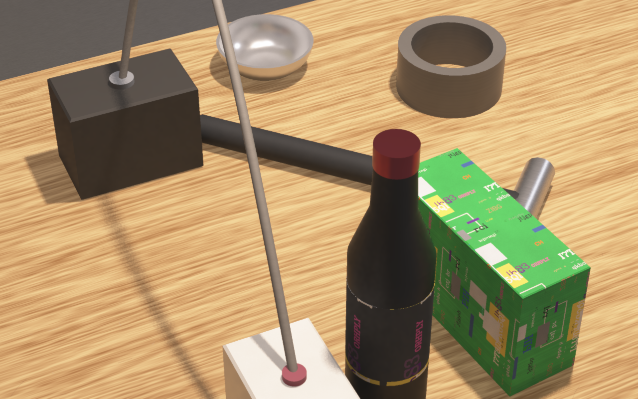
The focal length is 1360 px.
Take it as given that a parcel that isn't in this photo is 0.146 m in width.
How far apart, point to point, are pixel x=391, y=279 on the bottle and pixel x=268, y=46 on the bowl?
0.503 m
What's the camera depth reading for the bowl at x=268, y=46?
1.339 m
